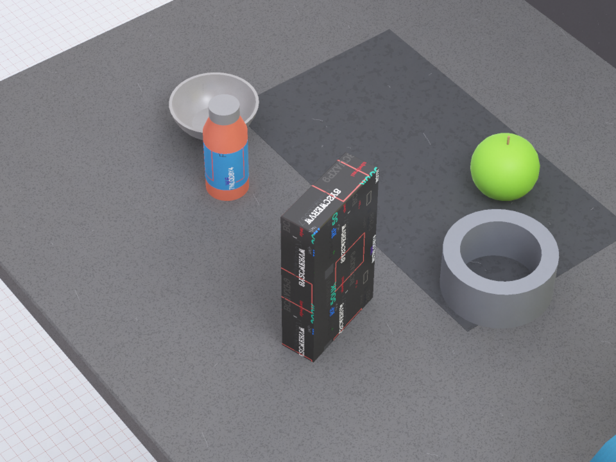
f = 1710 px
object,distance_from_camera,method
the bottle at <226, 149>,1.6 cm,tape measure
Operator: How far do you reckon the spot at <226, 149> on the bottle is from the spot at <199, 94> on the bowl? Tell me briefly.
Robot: Roughly 0.15 m.
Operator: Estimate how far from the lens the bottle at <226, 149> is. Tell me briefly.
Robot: I think there's been a mix-up: it looks like 1.65 m, not 1.6 cm.
